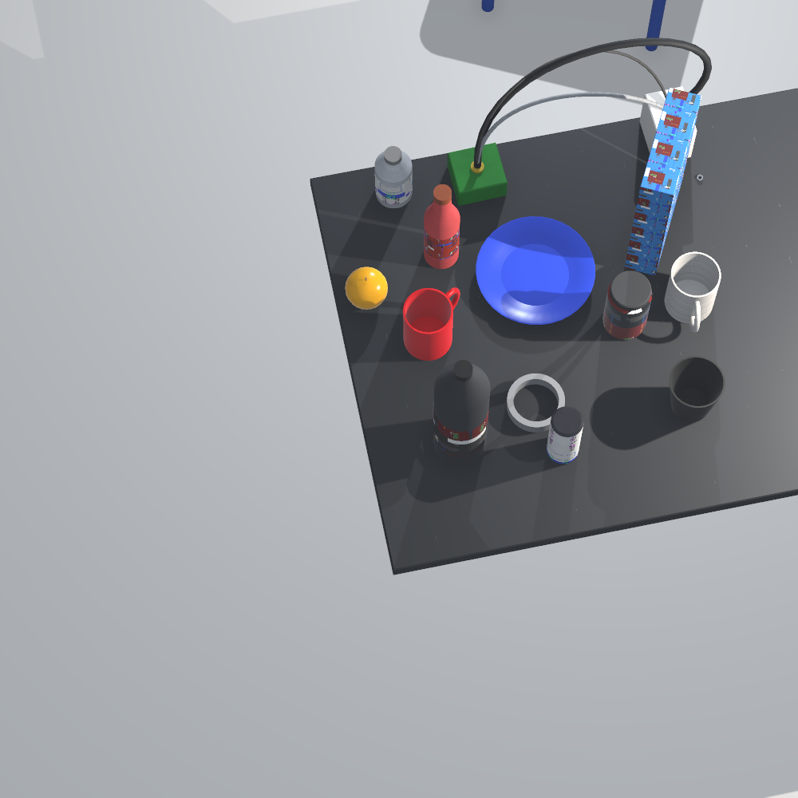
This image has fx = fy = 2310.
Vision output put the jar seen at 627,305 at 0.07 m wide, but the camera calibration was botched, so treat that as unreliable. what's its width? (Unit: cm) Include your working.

Depth ≈ 380.1 cm
Edge pixels: (605, 300), (649, 310)
Size in pixels = √((649 − 605)² + (310 − 300)²) = 45 px
True size = depth × size in pixels ÷ focal length = 380.1 × 45 ÷ 2310 = 7.4 cm
